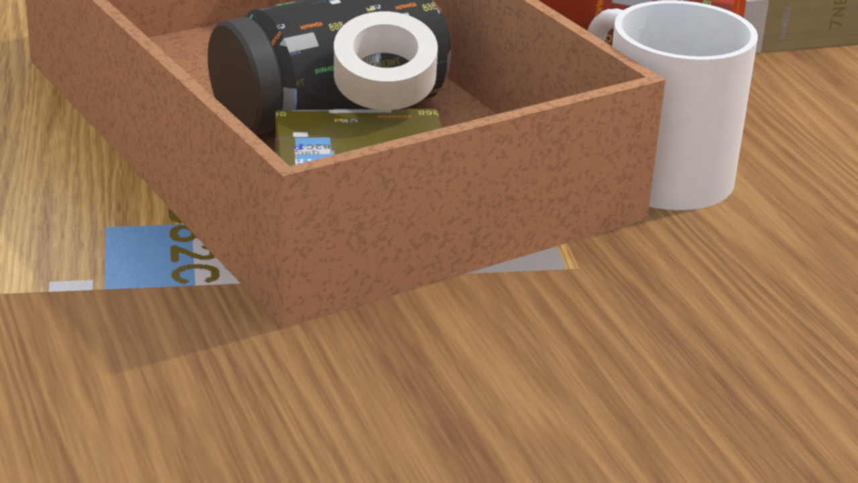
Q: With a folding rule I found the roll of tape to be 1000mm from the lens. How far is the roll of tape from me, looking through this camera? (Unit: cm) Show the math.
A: Distance from the camera ≈ 100.0 cm (given)
Answer: 100.0 cm
